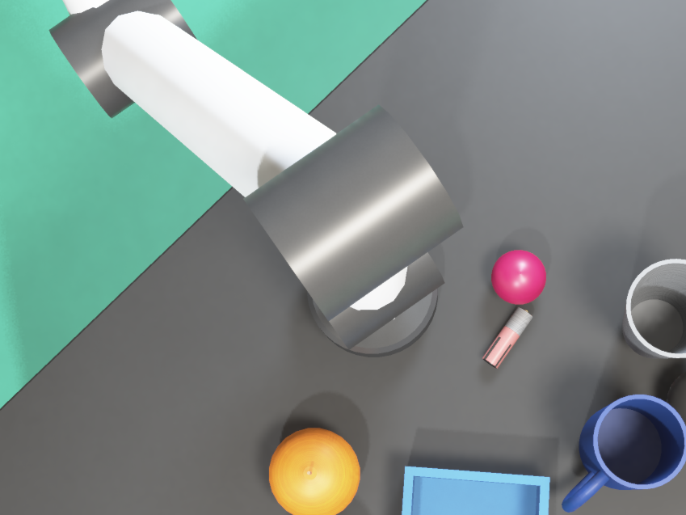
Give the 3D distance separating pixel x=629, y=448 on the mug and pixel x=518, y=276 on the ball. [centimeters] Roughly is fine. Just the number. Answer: 16
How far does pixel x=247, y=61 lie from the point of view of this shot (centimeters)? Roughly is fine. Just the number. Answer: 206
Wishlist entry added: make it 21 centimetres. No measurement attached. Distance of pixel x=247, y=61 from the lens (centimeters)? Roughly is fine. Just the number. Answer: 206
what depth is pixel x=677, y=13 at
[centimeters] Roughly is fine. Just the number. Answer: 112
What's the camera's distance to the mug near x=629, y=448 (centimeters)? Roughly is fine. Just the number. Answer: 105
